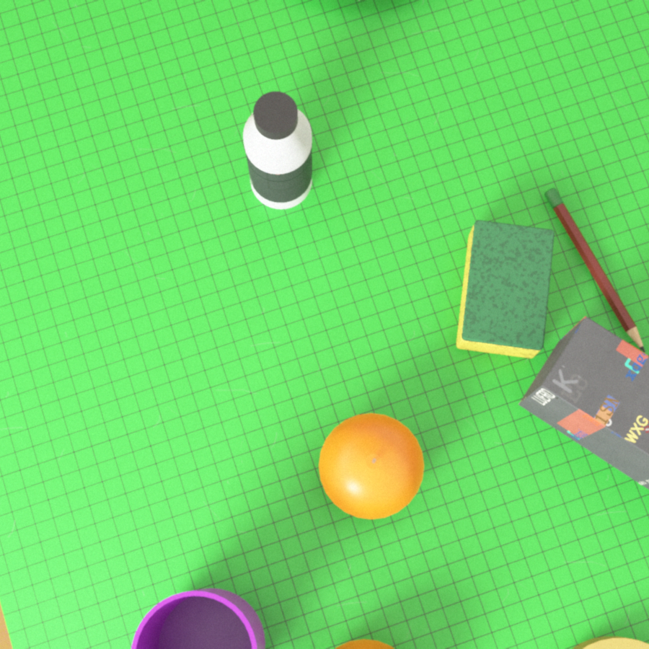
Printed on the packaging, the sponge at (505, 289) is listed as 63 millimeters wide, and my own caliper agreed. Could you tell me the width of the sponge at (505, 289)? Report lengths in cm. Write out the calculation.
Actual size = 6.3 cm (as stated)
There's nothing to calculate: the width is 6.3 cm.
